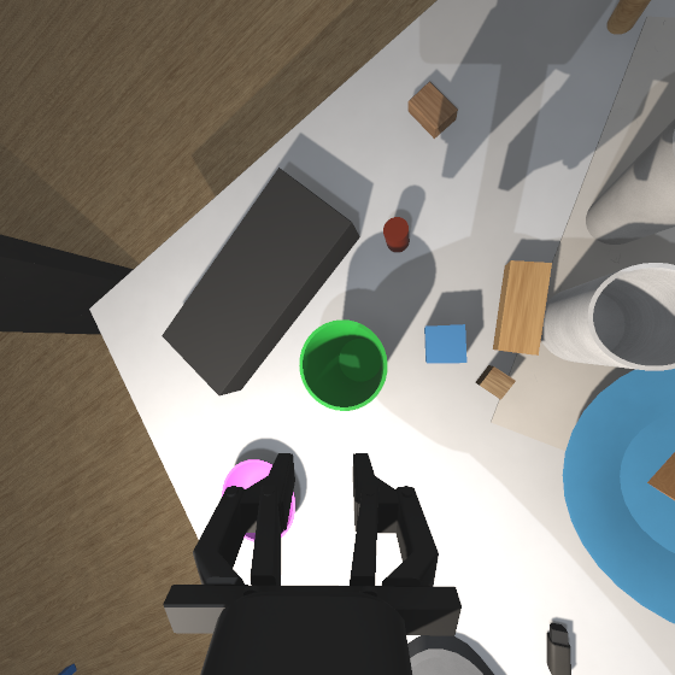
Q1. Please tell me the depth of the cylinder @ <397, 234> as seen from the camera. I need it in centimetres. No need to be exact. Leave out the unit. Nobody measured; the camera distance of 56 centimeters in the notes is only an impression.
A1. 28

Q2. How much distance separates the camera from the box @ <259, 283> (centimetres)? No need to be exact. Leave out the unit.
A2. 31

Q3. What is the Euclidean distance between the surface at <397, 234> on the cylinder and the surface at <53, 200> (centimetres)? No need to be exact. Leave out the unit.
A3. 194

